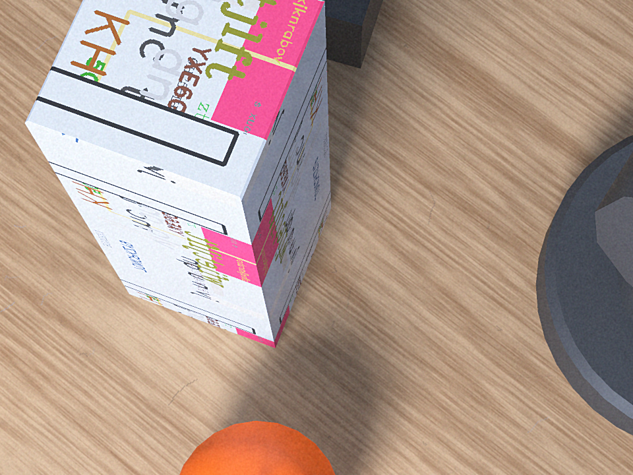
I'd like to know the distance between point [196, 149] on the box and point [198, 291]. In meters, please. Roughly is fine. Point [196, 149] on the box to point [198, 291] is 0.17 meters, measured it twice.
0.17

